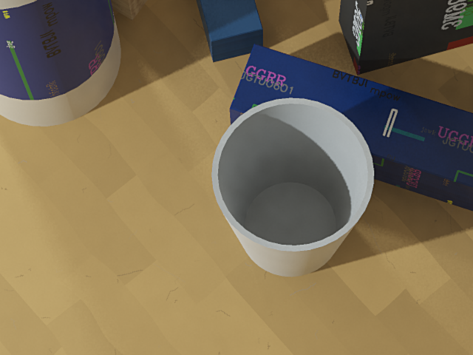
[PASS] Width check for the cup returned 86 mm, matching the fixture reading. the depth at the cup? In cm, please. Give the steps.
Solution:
Physical size ≈ 8.6 cm (your figure)
Endpoints: (224, 134), (352, 227)
Size in the image = √((352 − 224)² + (227 − 134)²) = 158 px
Focal length ≈ 1500 px
Depth = focal length × physical size ÷ size in the image = 1500 × 8.6 ÷ 158 = 81.6 cm
